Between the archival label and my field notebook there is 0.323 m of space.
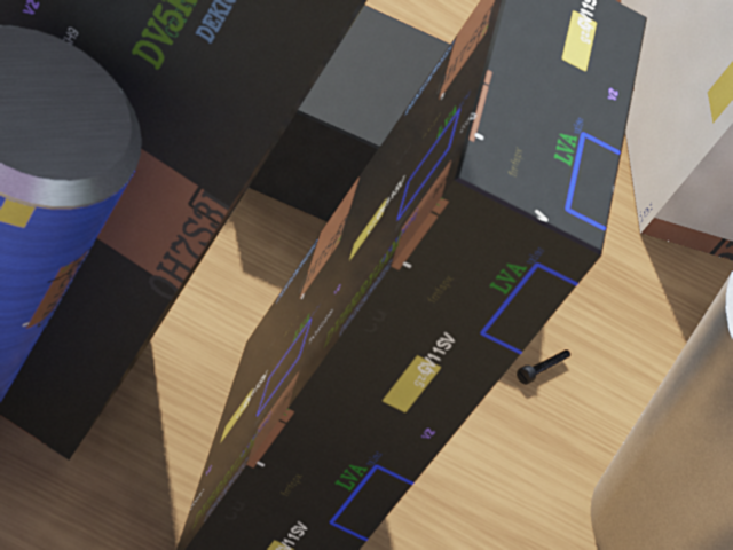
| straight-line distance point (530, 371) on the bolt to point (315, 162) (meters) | 0.093 |
